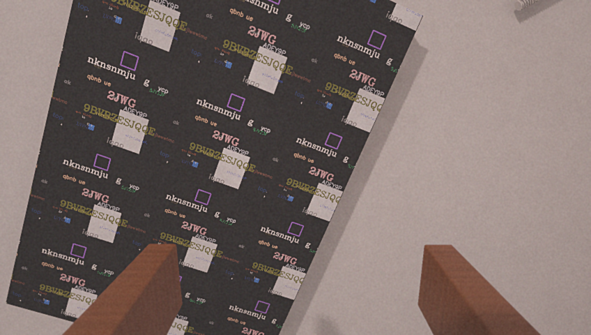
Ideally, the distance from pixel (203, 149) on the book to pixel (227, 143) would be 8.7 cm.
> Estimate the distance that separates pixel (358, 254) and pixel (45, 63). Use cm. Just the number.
22.1
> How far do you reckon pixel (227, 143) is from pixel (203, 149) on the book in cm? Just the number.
1.4
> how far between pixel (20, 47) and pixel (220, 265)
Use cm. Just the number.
16.6
